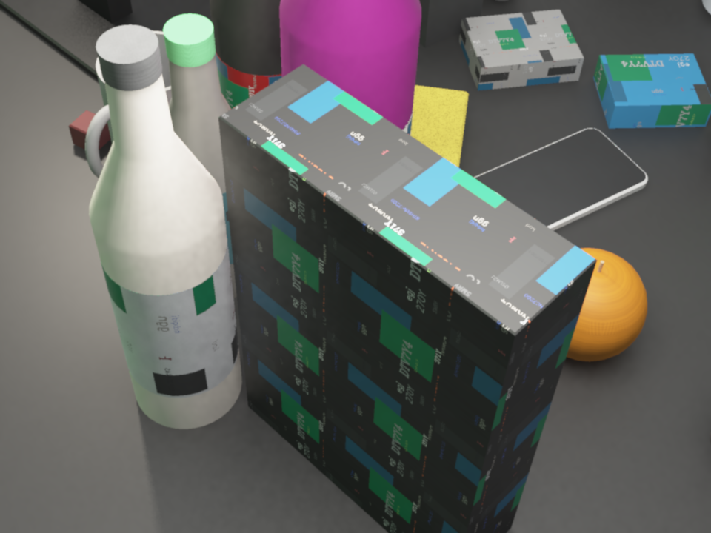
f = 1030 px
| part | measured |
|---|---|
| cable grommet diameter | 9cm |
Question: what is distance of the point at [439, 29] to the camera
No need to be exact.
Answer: 98cm

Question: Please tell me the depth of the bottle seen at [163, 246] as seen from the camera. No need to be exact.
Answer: 57cm

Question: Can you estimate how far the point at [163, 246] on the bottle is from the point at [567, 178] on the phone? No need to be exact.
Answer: 42cm

